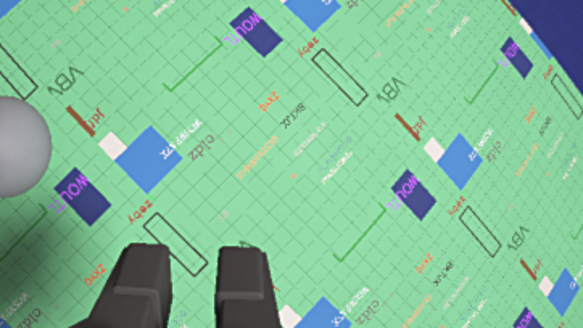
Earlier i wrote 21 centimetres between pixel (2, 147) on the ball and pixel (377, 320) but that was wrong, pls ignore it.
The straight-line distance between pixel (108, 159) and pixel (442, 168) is 22 centimetres.
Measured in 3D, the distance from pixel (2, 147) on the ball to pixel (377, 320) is 25 centimetres.
